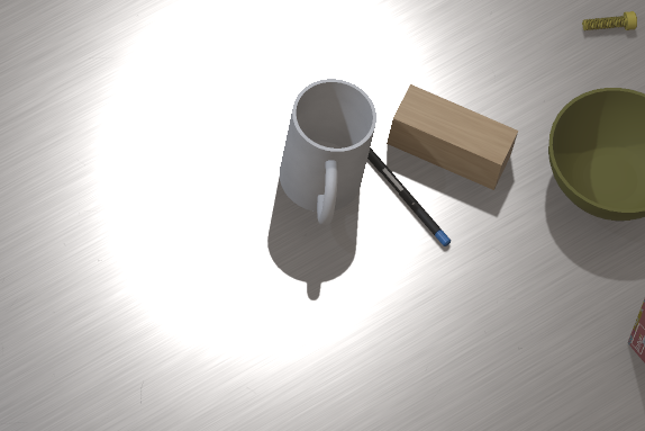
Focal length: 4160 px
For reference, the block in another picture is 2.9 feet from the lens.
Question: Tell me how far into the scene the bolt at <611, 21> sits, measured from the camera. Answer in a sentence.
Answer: The distance between the lens and the bolt at <611, 21> is 11.5 feet.

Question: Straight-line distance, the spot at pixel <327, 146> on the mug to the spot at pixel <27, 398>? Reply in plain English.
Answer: Straight-line distance, the spot at pixel <327, 146> on the mug to the spot at pixel <27, 398>: 1.1 feet.

